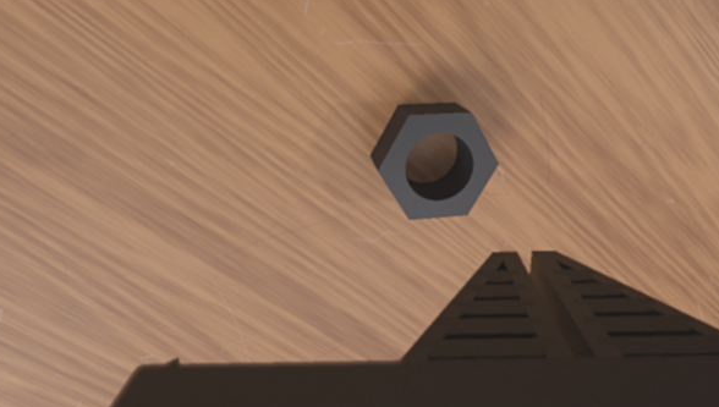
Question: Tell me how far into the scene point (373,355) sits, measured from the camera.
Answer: 8 inches

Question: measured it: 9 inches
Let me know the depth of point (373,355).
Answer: 9 inches

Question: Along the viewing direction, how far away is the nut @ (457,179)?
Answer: 8 inches

